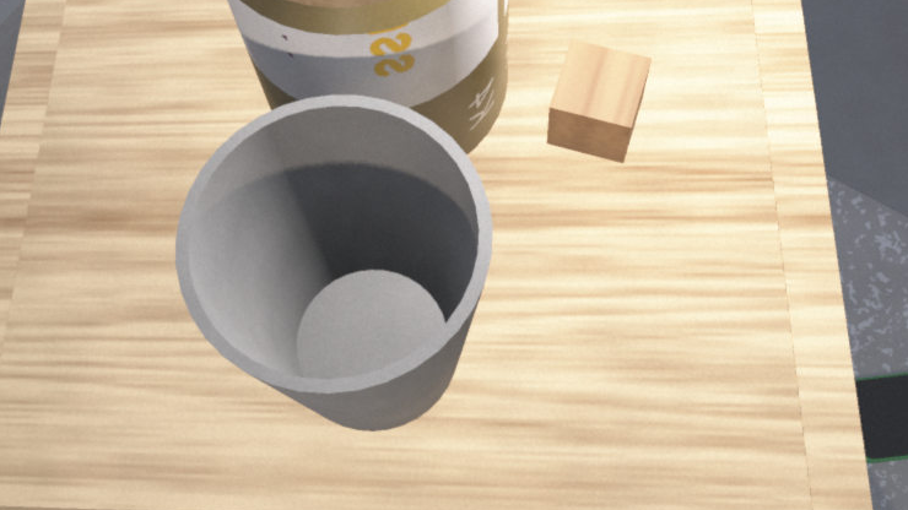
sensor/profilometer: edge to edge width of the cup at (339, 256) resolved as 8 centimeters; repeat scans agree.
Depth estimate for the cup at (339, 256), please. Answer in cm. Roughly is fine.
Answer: 36 centimeters
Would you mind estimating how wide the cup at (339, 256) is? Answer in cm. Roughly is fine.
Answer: 8 centimeters
